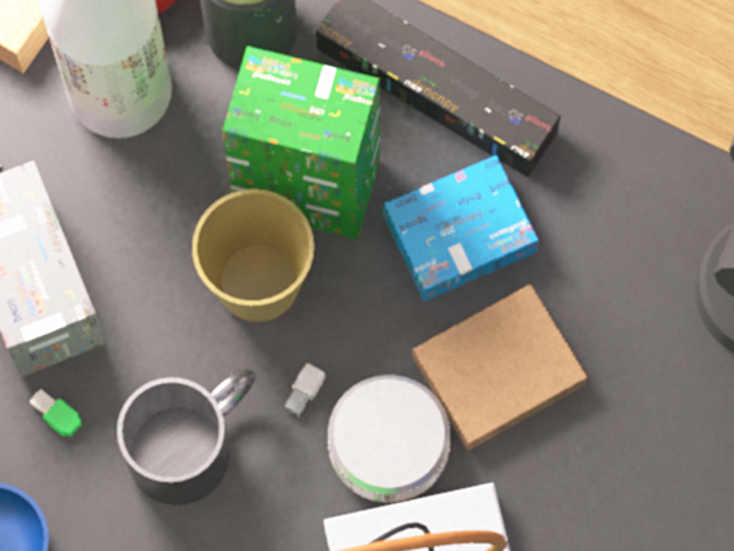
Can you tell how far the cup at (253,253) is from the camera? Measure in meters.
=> I'd estimate 2.09 meters.
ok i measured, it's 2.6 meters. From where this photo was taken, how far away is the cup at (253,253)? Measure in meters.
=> The camera is 2.6 meters from the cup at (253,253).
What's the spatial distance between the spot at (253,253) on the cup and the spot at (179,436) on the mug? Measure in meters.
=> 0.18 meters
